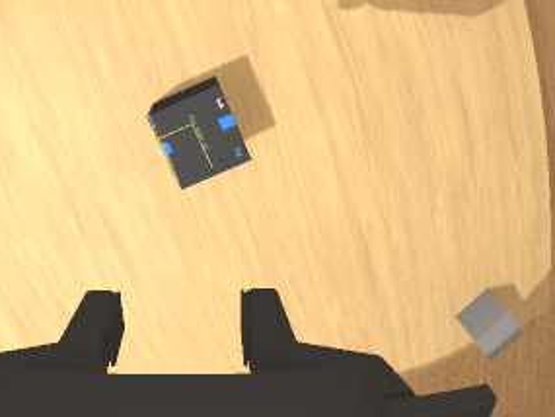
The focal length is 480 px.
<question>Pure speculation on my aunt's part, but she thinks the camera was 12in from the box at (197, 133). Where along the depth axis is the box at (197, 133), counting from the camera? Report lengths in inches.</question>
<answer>13.5in</answer>
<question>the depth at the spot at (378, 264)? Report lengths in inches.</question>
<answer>19in</answer>
